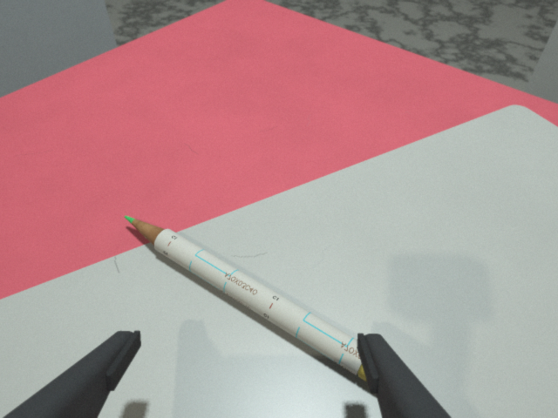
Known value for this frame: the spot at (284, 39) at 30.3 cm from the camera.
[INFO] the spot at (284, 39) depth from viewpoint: 30.3 cm
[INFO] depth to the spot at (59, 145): 22.3 cm
